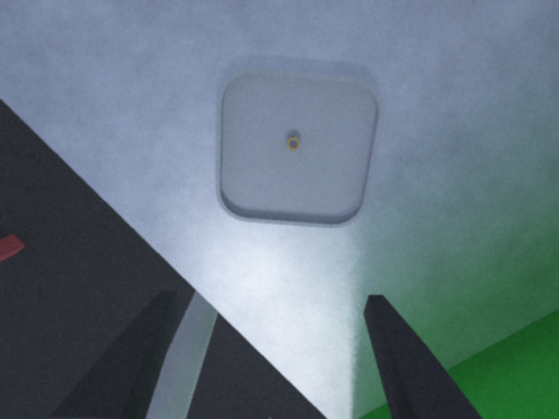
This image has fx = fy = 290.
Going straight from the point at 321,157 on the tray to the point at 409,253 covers 7.8 in.
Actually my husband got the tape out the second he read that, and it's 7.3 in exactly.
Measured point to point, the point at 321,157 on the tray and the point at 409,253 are 7.3 in apart.
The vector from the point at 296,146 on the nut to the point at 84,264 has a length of 54.2 in.
